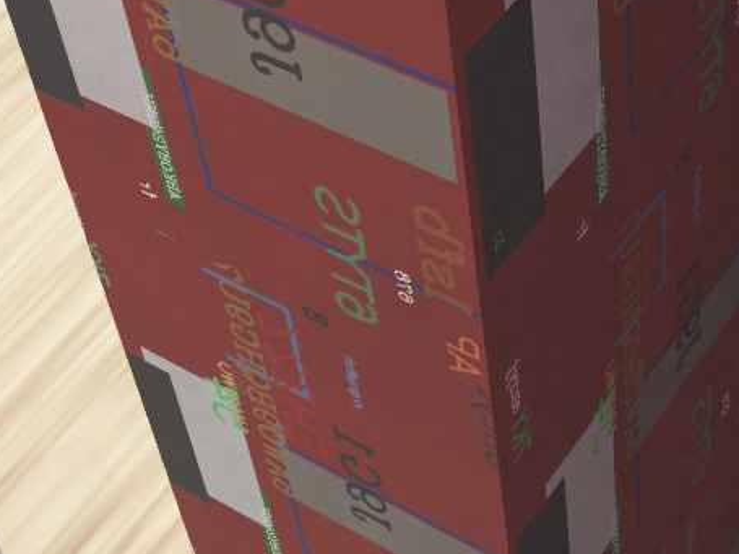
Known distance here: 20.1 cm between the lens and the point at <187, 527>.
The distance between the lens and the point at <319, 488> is 17.3 cm.
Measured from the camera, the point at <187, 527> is 20.1 cm away.
